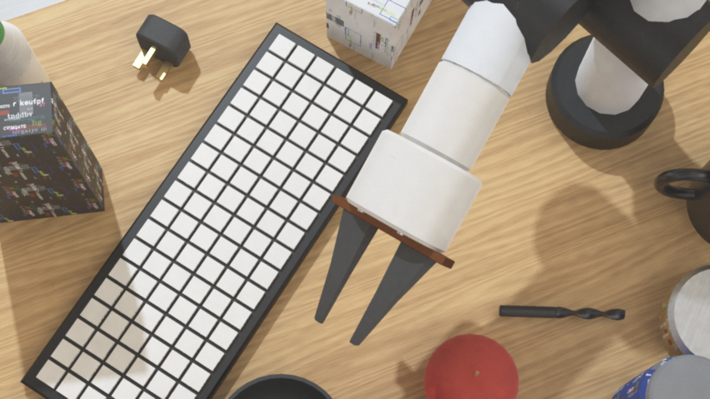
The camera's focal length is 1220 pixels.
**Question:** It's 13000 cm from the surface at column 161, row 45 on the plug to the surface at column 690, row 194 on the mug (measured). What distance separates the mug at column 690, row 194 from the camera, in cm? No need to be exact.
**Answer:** Around 98 cm.

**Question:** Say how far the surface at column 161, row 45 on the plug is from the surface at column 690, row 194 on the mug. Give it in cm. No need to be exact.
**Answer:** Roughly 44 cm. The 13000 cm figure must have the wrong number or unit.

